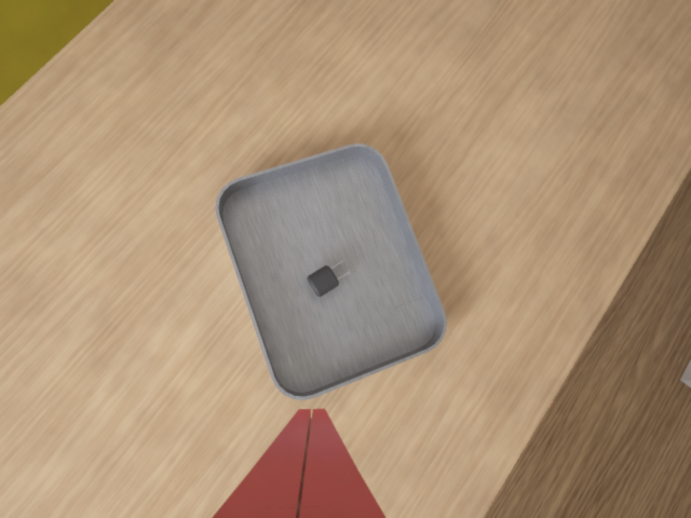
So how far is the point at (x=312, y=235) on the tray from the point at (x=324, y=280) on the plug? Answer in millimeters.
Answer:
The distance is about 54 mm.
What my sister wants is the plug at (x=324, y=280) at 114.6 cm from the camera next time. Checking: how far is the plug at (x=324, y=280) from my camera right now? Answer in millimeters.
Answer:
That's 415 mm.
